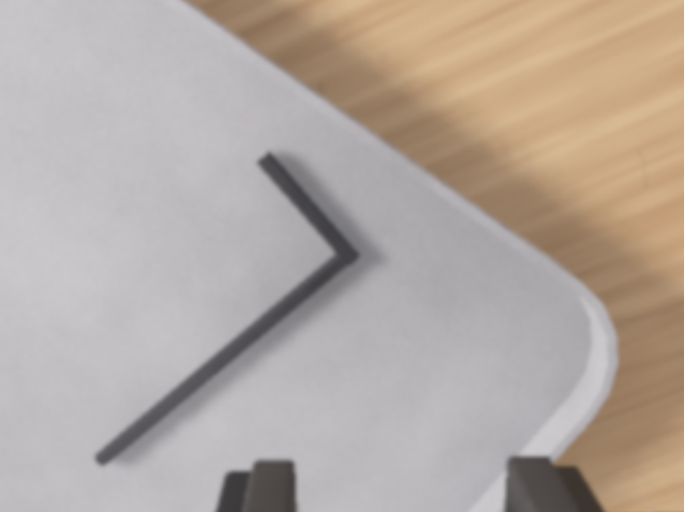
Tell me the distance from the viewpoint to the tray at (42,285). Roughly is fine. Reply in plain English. Seen from the camera, the tray at (42,285) lies at a depth of 17 centimeters.
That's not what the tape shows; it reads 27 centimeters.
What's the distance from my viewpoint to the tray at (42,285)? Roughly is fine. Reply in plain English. The depth of the tray at (42,285) is 27 centimeters.
